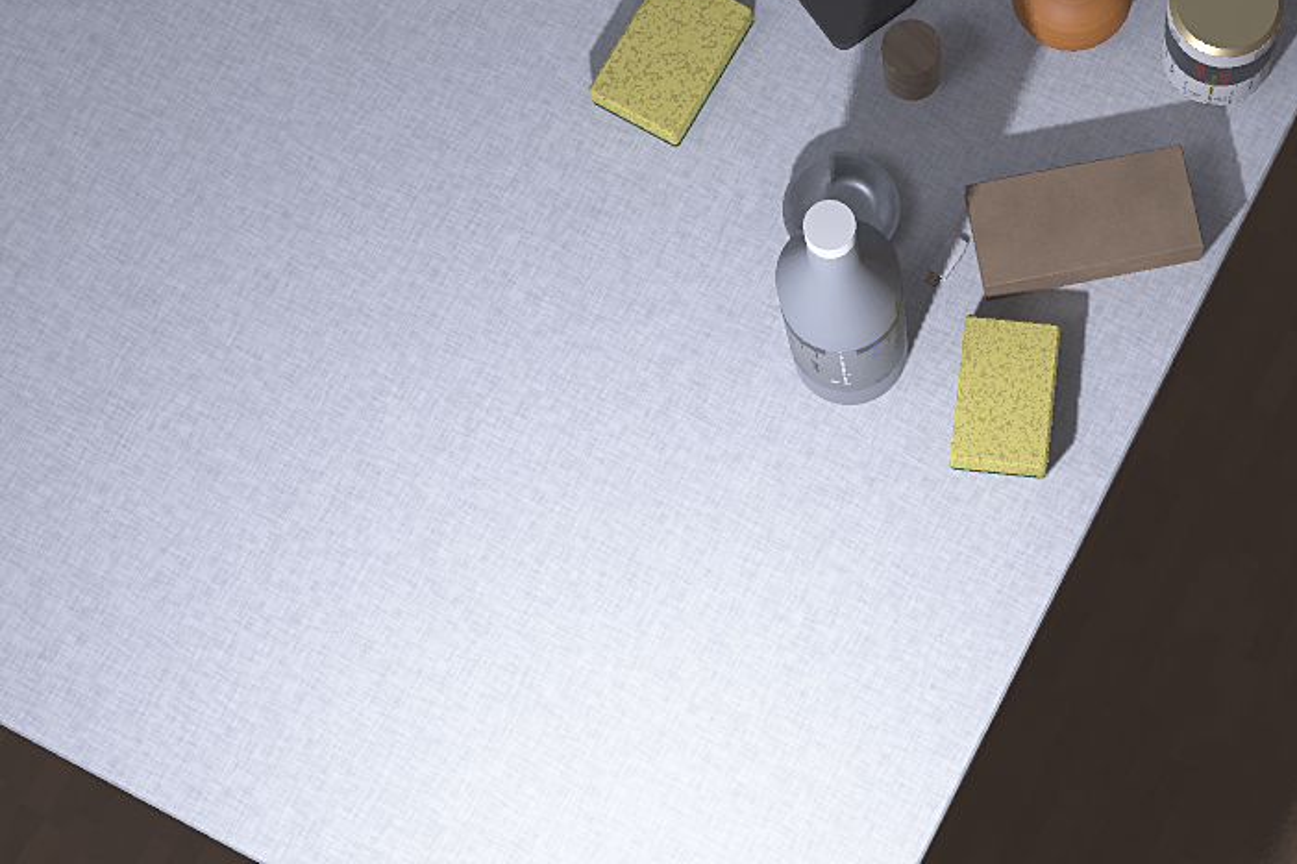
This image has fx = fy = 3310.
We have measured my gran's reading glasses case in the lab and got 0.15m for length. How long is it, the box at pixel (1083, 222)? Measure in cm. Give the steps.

Distance ≈ 216.1 cm
Opposite edges: (973, 243), (1191, 201)
Apparent size = sqrt((1191 - 973)^2 + (243 - 201)^2) = 222 px
Actual size = distance * apparent size / focal length = 216.1 * 222 / 3310 = 14.5 cm
